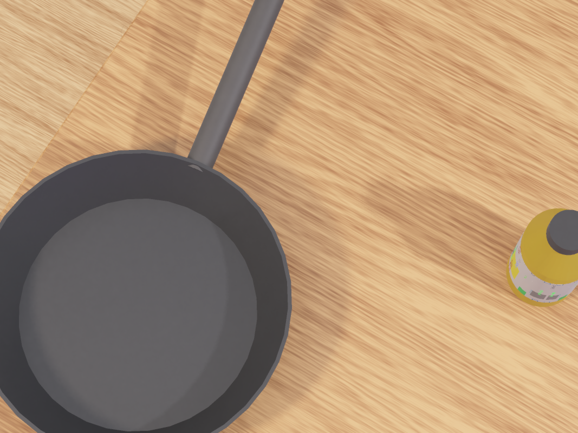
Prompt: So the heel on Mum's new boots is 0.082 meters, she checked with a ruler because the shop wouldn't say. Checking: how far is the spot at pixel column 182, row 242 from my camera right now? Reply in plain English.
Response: Its depth is about 1.107 meters.

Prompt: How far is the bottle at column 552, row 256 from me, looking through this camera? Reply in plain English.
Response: About 1.004 meters from the camera.

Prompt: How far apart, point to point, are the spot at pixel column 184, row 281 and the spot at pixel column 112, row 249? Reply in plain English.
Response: Around 0.063 meters, point to point.

